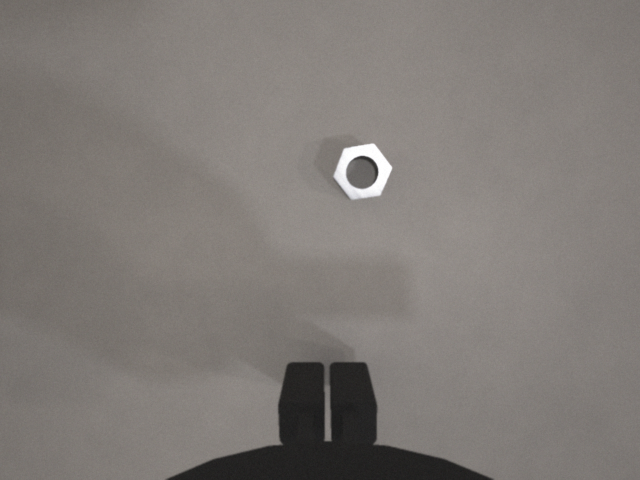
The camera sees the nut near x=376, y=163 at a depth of 74mm.
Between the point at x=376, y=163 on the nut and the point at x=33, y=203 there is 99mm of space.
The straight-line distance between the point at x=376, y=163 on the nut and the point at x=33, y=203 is 99mm.
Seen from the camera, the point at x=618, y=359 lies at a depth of 84mm.
